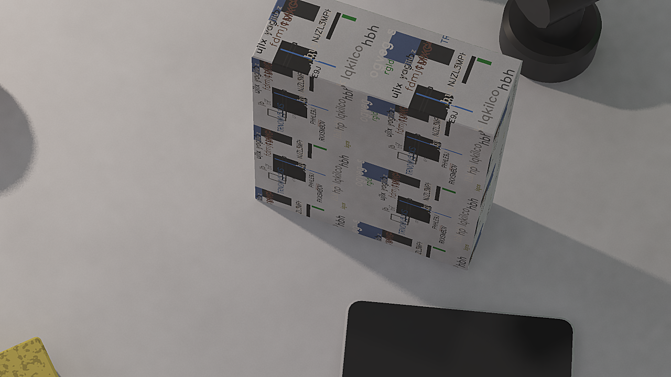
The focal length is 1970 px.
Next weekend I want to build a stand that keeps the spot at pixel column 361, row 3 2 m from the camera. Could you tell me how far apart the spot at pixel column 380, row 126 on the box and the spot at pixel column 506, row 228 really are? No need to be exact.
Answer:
~0.2 m
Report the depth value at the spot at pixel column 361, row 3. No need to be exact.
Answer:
~1.5 m
